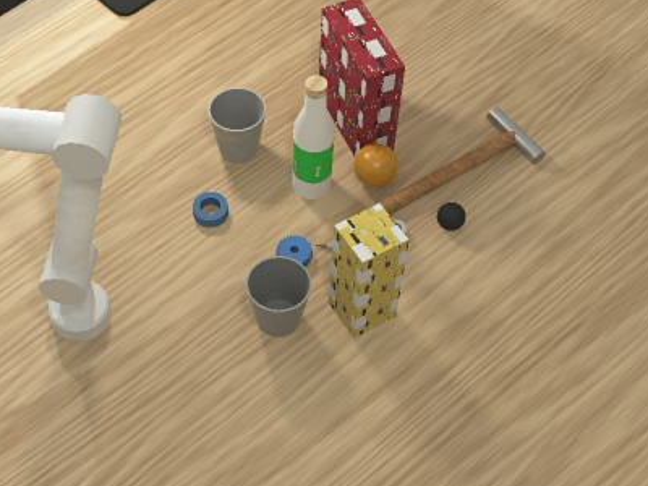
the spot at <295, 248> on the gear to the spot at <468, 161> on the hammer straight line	0.3 meters
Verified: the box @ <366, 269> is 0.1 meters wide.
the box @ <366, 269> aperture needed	0.1 meters
